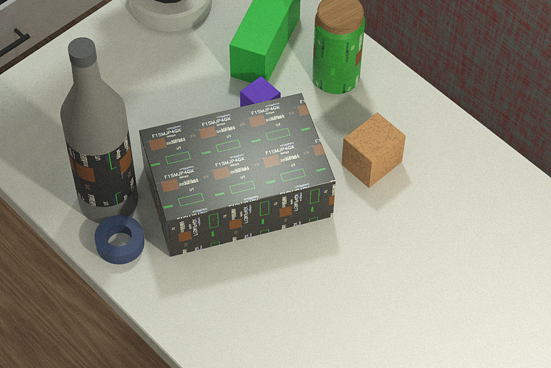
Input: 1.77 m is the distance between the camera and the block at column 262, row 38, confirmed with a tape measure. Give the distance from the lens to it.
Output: 1.77 m
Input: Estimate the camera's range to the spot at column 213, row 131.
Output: roughly 1.67 m
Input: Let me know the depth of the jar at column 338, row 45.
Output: roughly 1.71 m
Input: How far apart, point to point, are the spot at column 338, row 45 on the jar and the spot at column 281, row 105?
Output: roughly 0.11 m
